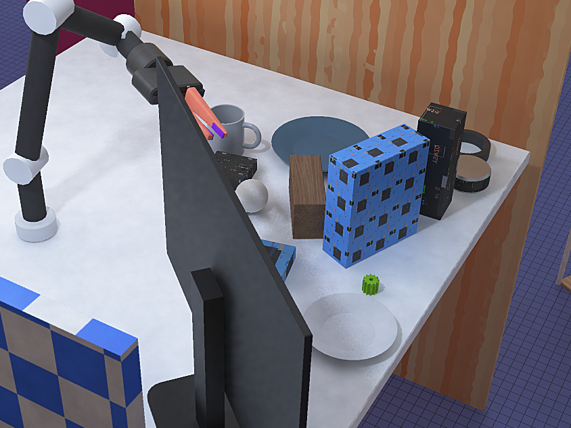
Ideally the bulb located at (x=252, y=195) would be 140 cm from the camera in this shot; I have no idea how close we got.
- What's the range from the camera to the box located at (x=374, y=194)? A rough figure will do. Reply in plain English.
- The distance from the camera to the box located at (x=374, y=194) is 156 cm.
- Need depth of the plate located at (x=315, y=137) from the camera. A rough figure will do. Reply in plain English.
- Seen from the camera, the plate located at (x=315, y=137) lies at a depth of 192 cm.
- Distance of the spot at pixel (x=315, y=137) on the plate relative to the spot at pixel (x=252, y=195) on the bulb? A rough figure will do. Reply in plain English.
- The straight-line distance between the spot at pixel (x=252, y=195) on the bulb and the spot at pixel (x=315, y=137) on the plate is 29 cm.
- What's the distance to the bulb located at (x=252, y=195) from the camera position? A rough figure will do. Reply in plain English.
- The bulb located at (x=252, y=195) is at a depth of 169 cm.
